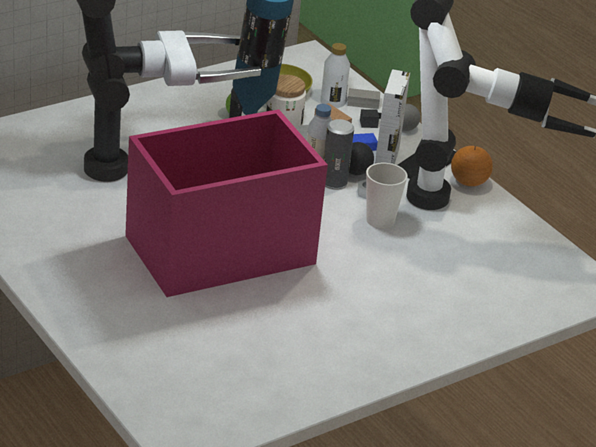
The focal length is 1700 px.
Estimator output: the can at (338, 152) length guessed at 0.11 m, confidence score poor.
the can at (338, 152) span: 0.14 m
